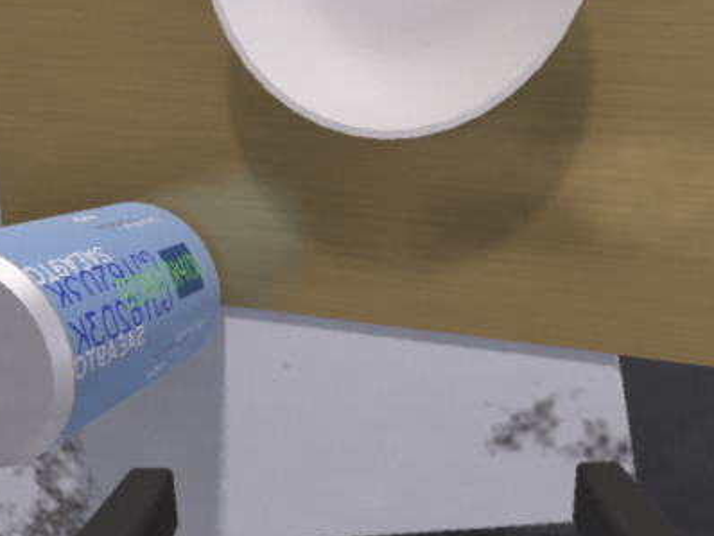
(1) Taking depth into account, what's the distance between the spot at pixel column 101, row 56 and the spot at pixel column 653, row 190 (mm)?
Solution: 226 millimeters
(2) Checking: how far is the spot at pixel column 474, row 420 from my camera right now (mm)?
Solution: 305 millimeters
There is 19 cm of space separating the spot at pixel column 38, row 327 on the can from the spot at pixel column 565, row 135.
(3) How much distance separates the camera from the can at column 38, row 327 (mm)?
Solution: 214 millimeters
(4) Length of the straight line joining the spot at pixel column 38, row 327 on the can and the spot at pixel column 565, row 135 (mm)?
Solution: 190 millimeters
